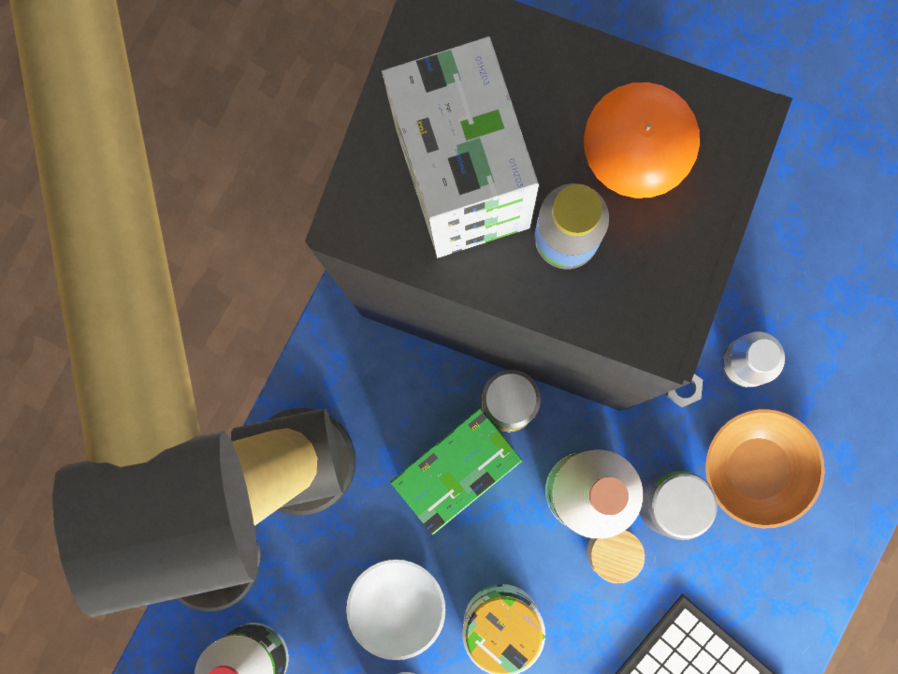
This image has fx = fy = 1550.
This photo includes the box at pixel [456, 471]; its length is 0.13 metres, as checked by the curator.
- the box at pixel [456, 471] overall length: 0.13 metres
